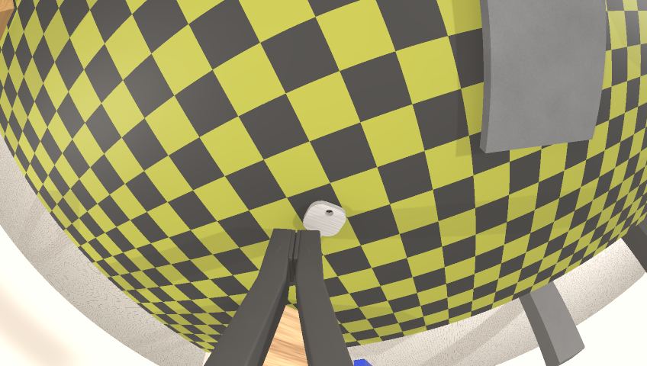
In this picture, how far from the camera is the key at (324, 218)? 13cm.
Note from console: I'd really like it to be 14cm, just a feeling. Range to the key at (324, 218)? 13cm.
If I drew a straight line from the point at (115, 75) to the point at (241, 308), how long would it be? 12cm.
